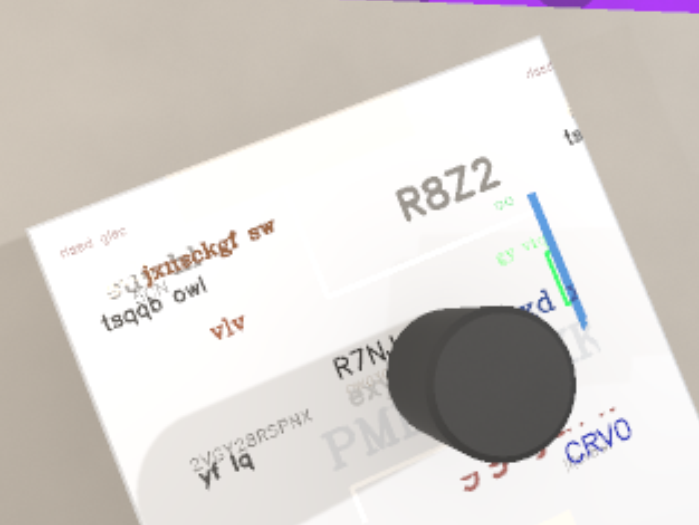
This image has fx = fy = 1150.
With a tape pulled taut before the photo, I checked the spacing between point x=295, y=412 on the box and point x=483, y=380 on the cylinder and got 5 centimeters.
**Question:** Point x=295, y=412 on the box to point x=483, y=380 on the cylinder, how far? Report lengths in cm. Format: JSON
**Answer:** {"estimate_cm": 5}

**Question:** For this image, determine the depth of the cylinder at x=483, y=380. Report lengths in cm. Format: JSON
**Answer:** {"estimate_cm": 18.2}

